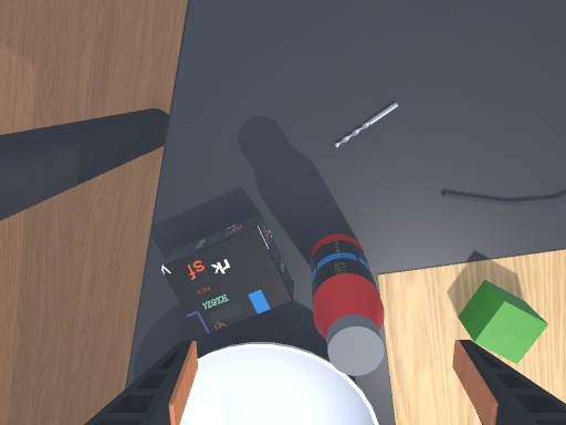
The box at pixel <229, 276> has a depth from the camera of 14 inches.
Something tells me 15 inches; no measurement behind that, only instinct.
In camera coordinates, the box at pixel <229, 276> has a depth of 14 inches.
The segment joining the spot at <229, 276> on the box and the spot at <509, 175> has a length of 9 inches.
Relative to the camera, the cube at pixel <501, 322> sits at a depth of 14 inches.
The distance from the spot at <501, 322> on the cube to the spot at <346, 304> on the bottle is 6 inches.
